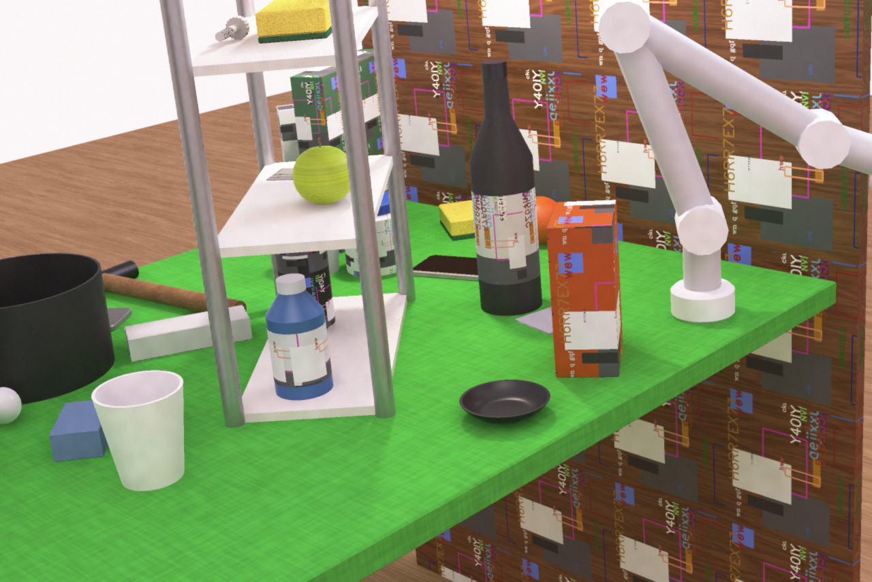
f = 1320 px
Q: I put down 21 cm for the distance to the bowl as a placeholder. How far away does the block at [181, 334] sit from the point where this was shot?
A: approx. 157 cm
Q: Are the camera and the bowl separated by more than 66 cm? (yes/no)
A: yes
